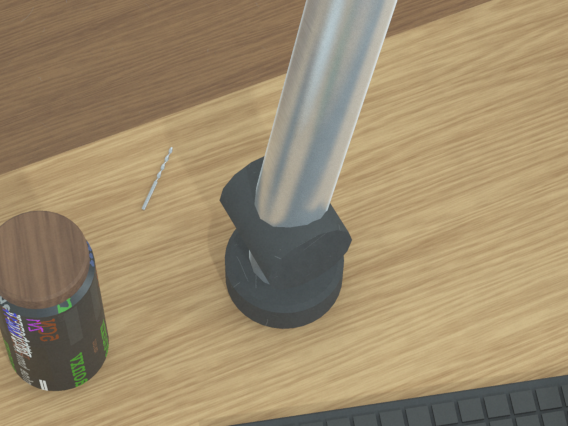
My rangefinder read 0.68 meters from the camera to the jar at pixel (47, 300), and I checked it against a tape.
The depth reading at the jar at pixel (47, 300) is 0.68 meters.
